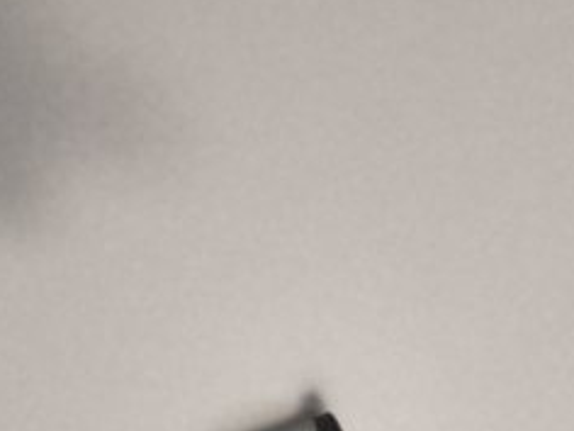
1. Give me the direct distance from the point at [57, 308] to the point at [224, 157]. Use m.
About 0.065 m, straight-line.
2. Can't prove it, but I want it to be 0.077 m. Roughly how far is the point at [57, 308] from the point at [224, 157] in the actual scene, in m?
Around 0.065 m, point to point.
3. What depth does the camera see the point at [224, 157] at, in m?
That's 0.202 m.
